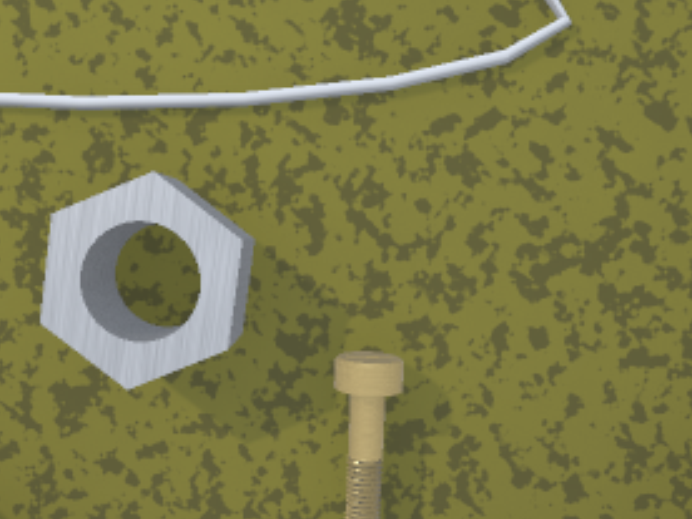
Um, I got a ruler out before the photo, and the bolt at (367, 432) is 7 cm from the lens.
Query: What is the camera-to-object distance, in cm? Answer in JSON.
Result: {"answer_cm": 7}
